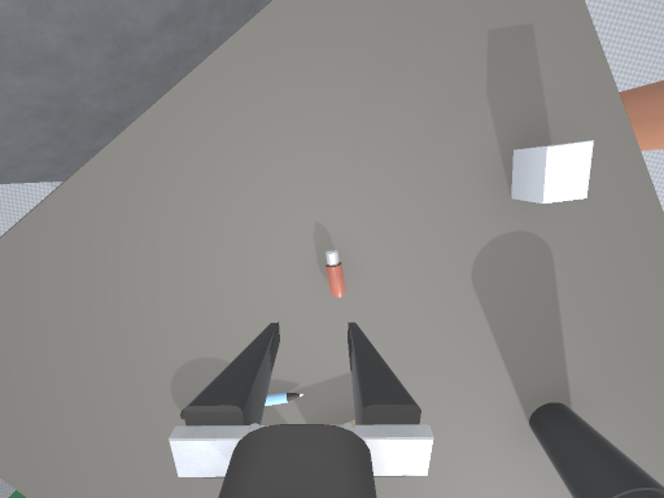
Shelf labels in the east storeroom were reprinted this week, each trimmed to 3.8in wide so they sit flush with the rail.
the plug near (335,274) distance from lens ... 10.2in
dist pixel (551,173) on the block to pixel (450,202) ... 2.9in
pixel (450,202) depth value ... 10.1in
